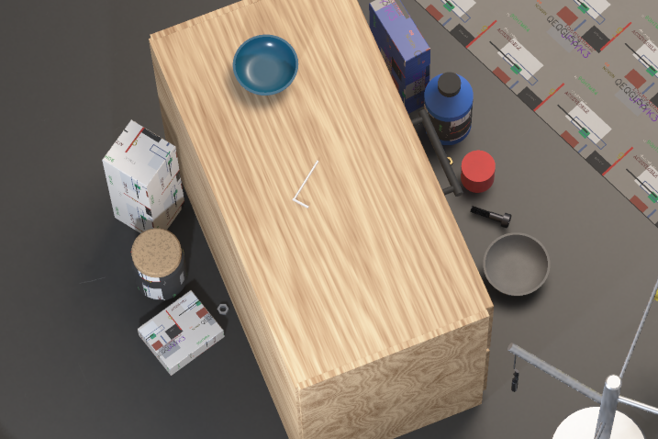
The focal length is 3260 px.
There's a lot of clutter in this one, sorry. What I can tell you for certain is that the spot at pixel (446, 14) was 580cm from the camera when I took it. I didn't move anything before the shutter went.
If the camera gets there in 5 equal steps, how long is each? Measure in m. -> Going by the figure you gave, it's 1.16 m.
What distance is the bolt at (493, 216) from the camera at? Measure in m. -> 4.81 m.
